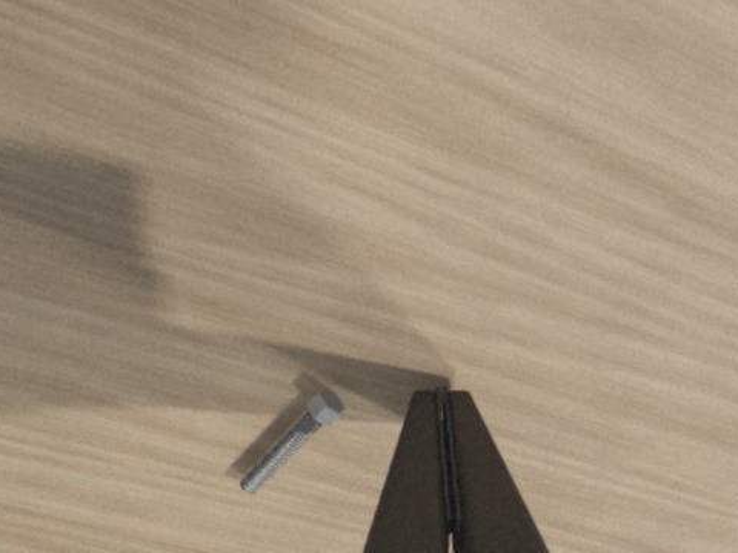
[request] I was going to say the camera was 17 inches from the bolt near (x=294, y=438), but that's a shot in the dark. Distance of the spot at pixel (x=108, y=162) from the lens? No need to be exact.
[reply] 5 inches
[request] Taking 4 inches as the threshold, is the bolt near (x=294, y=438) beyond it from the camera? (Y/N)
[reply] Y
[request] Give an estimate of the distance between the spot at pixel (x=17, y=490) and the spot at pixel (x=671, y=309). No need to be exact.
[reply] 5 inches
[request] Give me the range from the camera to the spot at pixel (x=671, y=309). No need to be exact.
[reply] 6 inches
